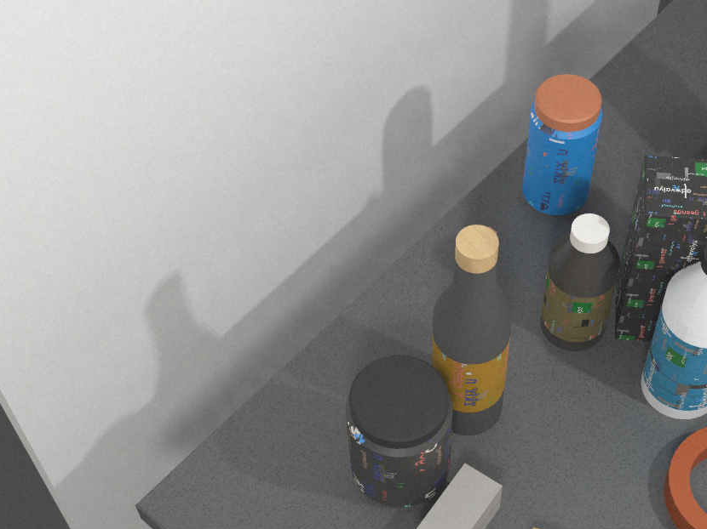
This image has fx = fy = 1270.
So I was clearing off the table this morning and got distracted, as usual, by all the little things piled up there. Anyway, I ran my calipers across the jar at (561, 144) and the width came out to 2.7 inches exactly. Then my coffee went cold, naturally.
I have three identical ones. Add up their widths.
8.1 inches

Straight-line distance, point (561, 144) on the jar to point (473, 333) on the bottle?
10.9 inches

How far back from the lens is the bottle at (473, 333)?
42 inches

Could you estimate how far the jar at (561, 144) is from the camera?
49.2 inches

